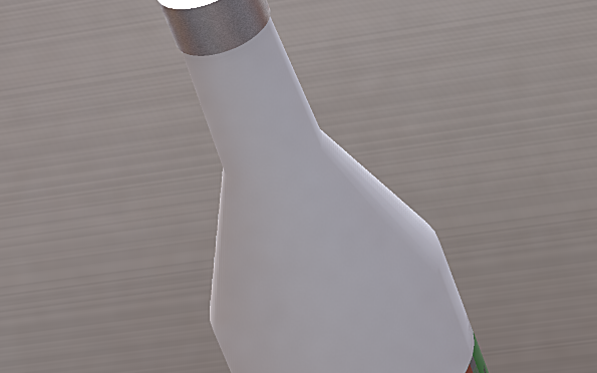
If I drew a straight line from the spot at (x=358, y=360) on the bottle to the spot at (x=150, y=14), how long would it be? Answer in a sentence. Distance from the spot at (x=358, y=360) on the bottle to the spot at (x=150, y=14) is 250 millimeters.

I get 250 millimeters.

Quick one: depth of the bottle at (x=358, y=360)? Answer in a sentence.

The camera is 1203 millimeters from the bottle at (x=358, y=360).

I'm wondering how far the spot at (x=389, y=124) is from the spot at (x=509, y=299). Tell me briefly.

Straight line: 94 millimeters.

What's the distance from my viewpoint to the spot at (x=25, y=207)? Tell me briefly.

1479 millimeters from the camera.

